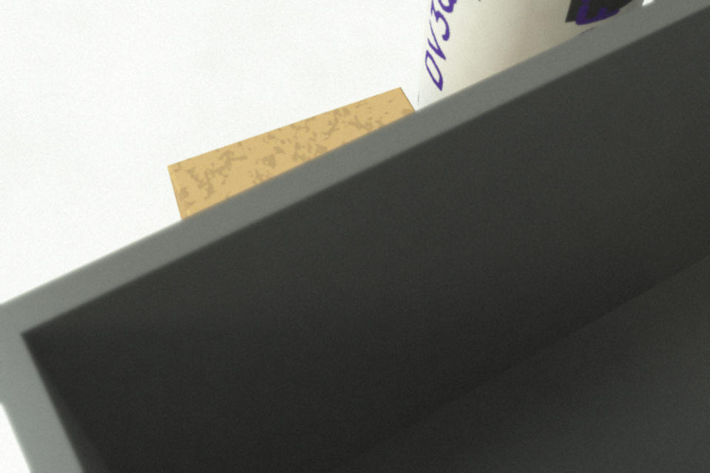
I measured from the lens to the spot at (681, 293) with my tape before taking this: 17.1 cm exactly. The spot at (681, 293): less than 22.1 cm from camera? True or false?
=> true
